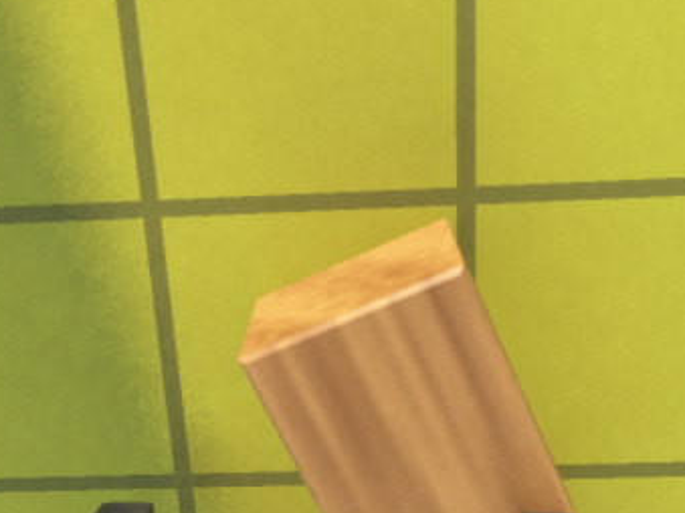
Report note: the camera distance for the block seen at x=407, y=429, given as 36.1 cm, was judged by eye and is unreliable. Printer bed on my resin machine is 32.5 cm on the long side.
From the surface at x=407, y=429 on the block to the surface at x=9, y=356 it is 7.2 cm.
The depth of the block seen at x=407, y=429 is 11.5 cm.
